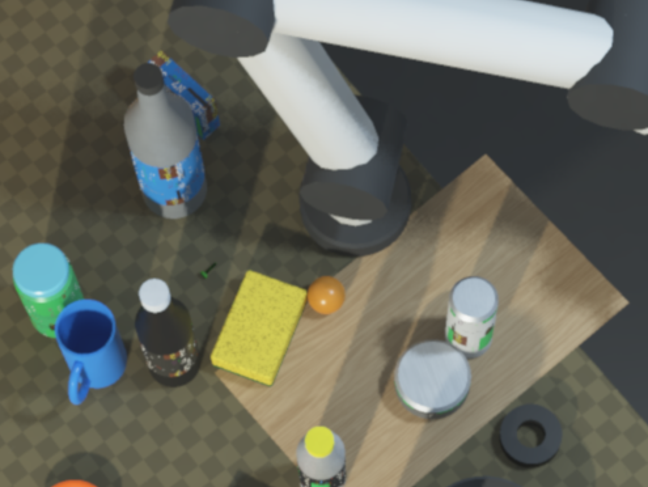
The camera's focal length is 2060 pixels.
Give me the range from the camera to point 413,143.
around 3.42 m
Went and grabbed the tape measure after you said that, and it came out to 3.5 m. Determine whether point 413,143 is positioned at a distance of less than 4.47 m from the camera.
yep
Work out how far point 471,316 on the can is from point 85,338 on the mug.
around 0.46 m
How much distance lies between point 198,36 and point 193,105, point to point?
around 0.44 m
